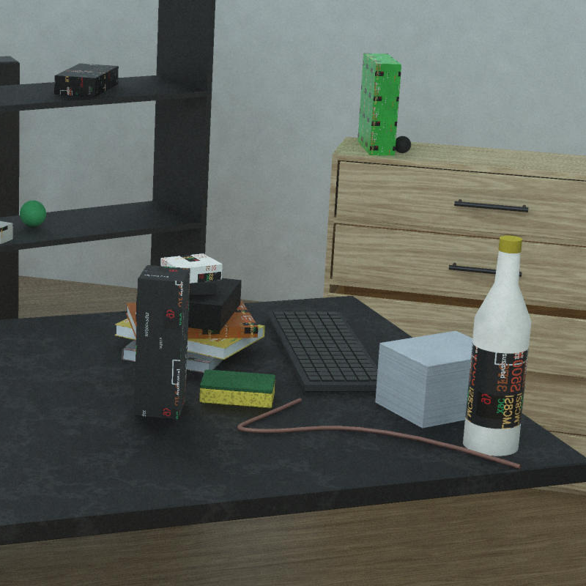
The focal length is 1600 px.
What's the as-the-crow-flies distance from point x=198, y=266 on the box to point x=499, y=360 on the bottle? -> 1.8 ft
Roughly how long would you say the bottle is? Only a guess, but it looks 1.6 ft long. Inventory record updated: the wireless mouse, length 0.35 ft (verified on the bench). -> 1 ft
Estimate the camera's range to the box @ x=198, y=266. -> 8.4 ft
